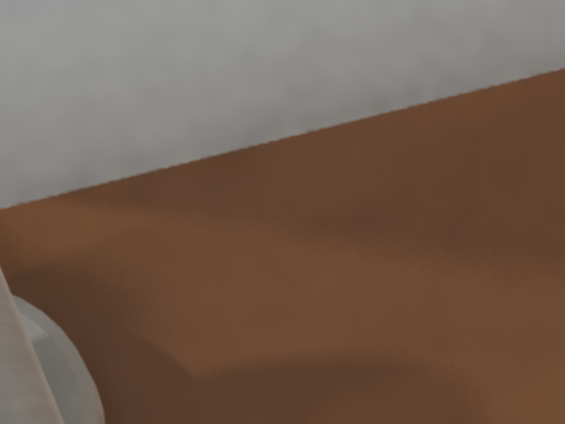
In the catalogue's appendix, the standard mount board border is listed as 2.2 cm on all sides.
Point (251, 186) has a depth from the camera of 94.6 cm.
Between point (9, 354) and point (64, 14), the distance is 26.3 cm.
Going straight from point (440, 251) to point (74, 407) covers 12.3 cm.
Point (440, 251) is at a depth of 94 cm.
